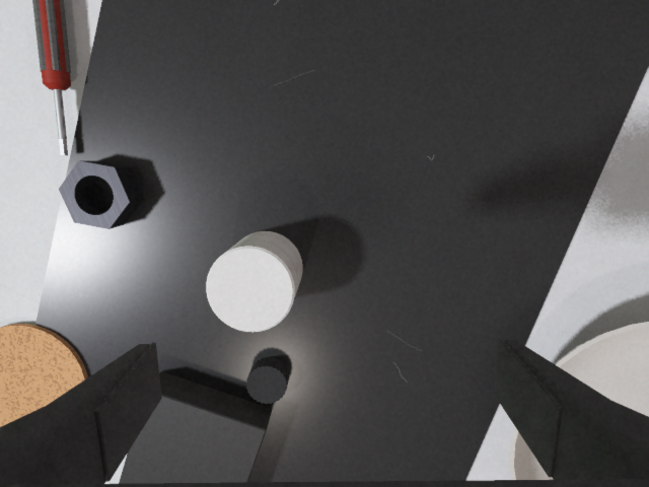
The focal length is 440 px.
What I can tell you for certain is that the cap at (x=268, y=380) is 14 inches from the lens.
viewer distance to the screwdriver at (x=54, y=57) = 12 inches
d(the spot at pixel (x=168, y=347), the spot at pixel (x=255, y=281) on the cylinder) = 5 inches
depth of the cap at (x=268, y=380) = 14 inches
